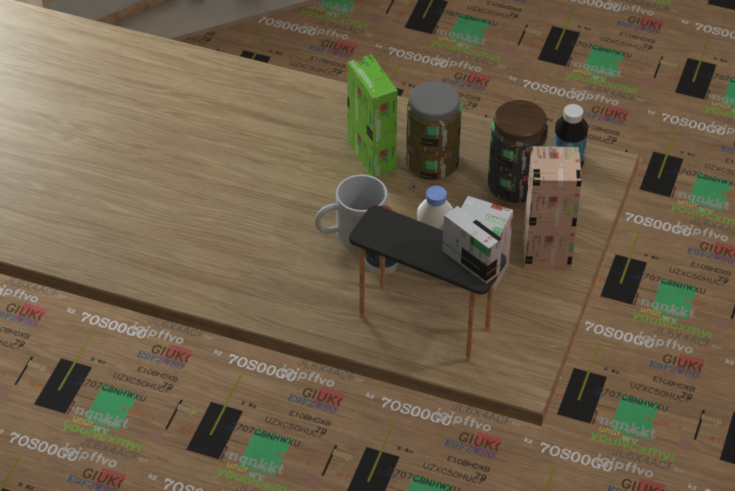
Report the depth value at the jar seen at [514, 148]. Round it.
3 m.

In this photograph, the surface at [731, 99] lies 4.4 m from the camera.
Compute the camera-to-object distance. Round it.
4.4 m.

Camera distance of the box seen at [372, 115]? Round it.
3 m.

